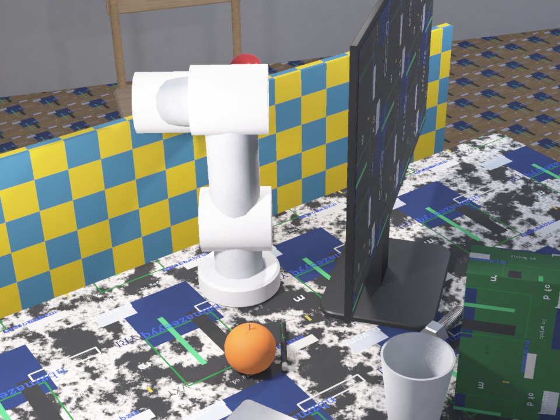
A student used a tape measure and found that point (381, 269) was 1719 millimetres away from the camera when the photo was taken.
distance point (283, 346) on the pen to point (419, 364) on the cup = 246 millimetres
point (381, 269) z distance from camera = 1719 millimetres
